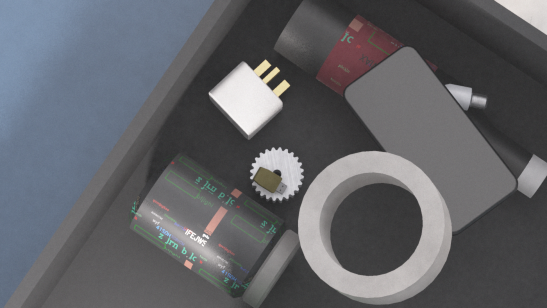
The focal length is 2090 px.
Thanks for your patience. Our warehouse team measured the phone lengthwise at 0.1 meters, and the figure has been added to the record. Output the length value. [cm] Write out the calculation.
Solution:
Real size ≈ 10.0 cm (from the question)
There's nothing to calculate: the length is 10.0 cm.
